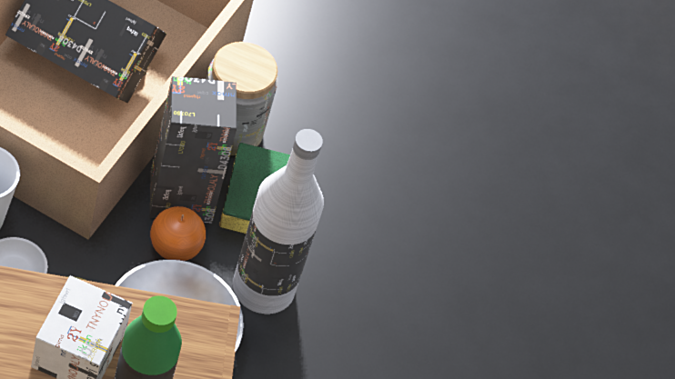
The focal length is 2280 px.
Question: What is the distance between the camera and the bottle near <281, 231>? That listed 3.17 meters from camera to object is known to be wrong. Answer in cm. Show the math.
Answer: Real span ≈ 7.4 cm
Endpoints: (253, 210), (315, 231)
Span in the image = √((315 - 253)² + (231 - 210)²) = 65 px
Depth = focal length · real span / span in the image = 2280 · 7.4 / 65 = 259.6 cm
